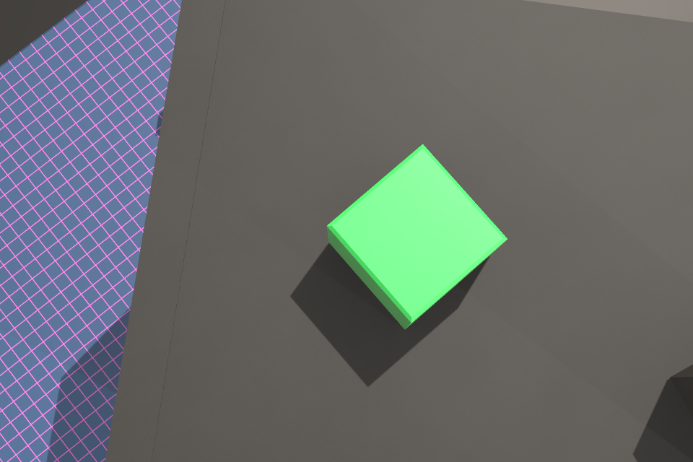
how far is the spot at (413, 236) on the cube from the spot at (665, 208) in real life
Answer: 9.4 centimeters
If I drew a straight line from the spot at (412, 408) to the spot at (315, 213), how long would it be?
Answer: 7 centimeters
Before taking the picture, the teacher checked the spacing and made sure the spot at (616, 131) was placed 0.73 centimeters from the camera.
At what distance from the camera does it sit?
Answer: I think there's been a mix-up: it looks like 35.6 centimeters, not 0.73 centimeters.
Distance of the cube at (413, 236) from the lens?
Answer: 31.3 centimeters
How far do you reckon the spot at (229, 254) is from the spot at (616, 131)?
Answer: 13.4 centimeters
